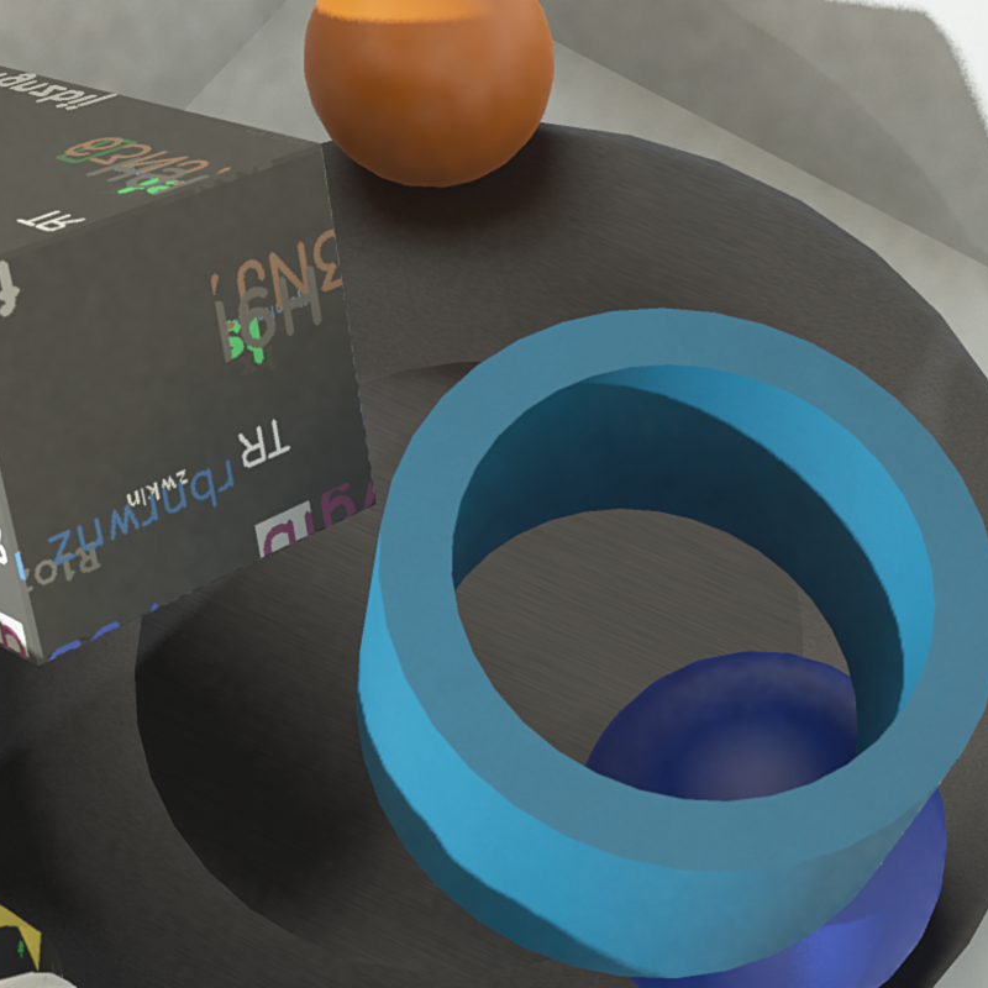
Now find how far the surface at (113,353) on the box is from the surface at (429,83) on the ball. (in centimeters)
13.9 centimeters
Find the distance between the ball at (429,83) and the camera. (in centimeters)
48.3 centimeters
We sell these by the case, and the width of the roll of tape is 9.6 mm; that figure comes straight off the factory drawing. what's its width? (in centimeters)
About 9.6 centimeters, going by the photo. Is 9.6 mm a typo?
